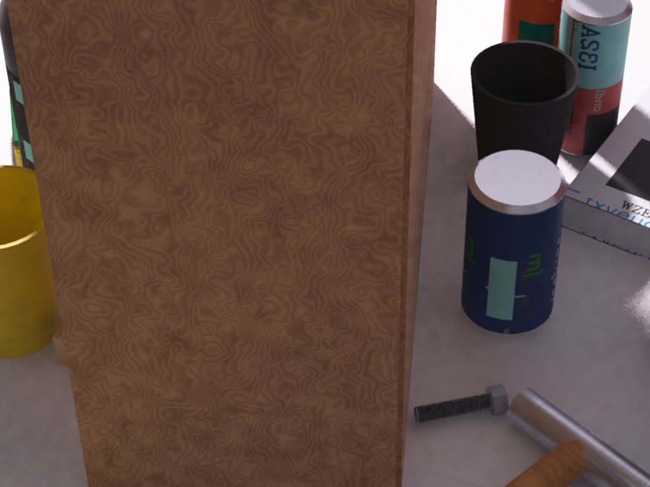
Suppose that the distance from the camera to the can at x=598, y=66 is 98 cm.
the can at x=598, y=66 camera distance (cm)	98
